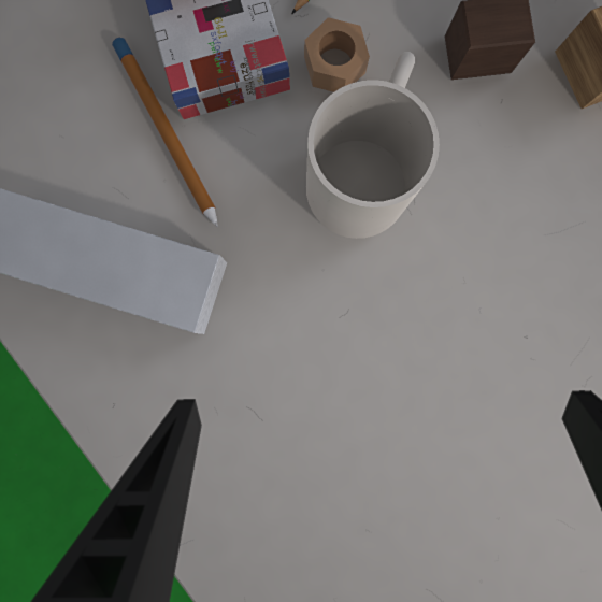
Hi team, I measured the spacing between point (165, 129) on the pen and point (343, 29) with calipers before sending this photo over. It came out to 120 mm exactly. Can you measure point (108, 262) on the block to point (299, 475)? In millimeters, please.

approx. 160 mm

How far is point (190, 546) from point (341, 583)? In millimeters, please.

approx. 88 mm

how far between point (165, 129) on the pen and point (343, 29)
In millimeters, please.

120 mm

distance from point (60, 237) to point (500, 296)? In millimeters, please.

approx. 252 mm

